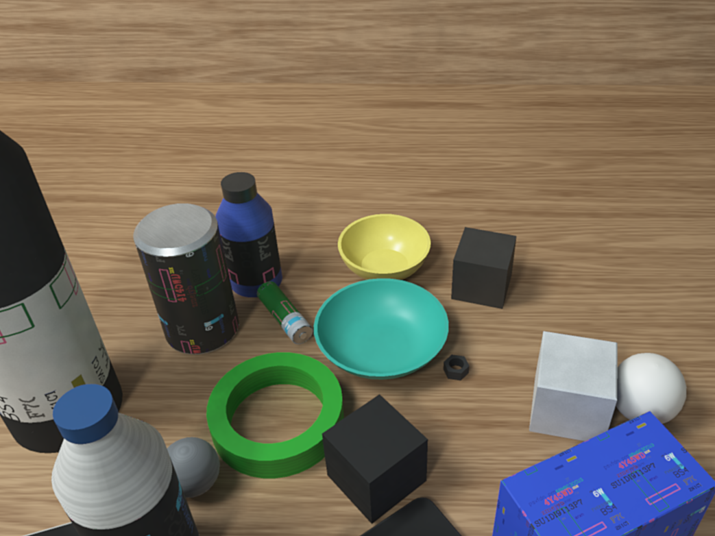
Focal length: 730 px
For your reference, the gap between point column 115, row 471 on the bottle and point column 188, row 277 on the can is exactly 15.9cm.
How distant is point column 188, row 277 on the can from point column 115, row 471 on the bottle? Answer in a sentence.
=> Between point column 115, row 471 on the bottle and point column 188, row 277 on the can, the distance is 15.9cm.
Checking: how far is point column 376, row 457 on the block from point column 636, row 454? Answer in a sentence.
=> Point column 376, row 457 on the block and point column 636, row 454 are 13.1cm apart.
